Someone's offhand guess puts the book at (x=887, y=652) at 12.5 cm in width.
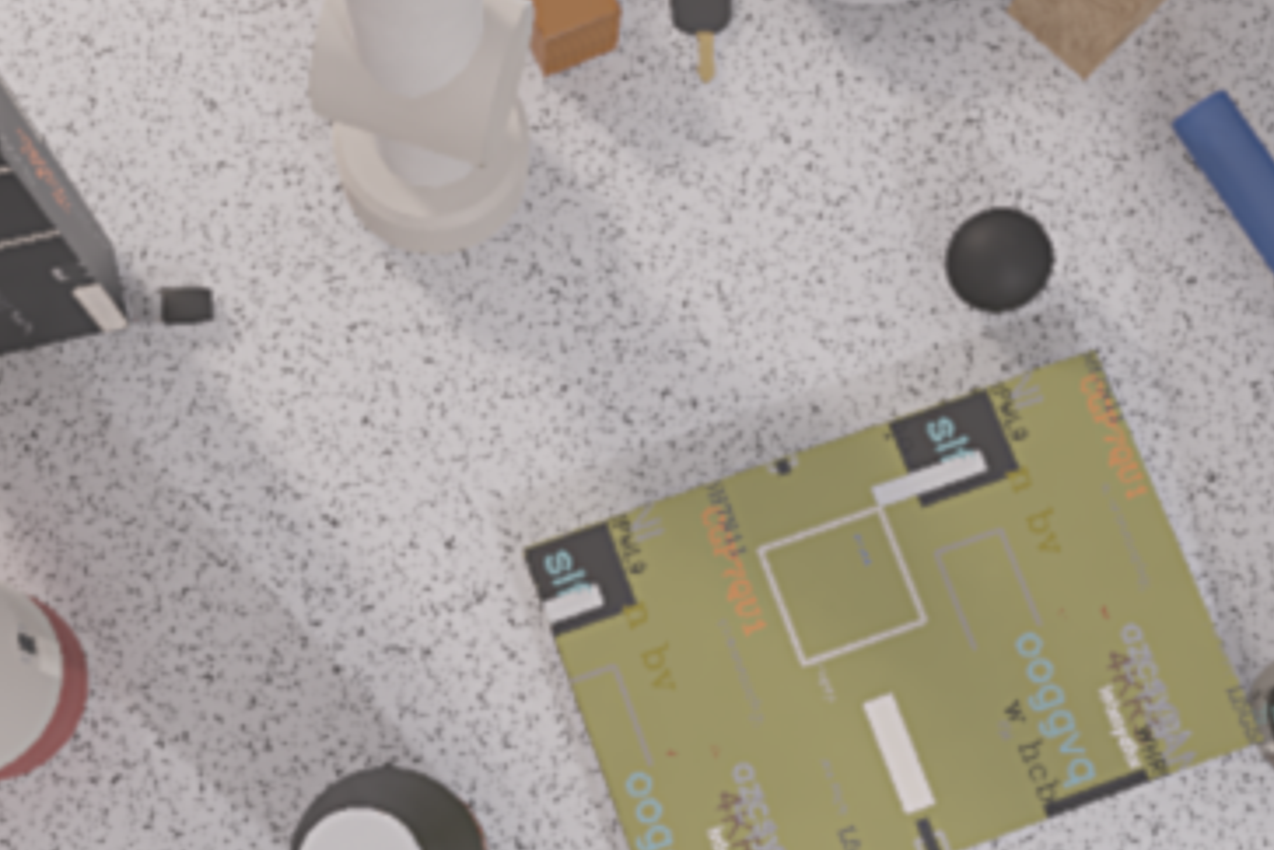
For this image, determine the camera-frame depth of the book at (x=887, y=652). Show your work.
Physical span ≈ 16.5 cm
Edge pixels: (819, 447), (965, 848)
Apparent span = √((965 − 819)² + (848 − 447)²) = 427 px
Focal length ≈ 1610 px
Depth = focal length × physical span ÷ apparent span = 1610 × 16.5 ÷ 427 = 62.2 cm
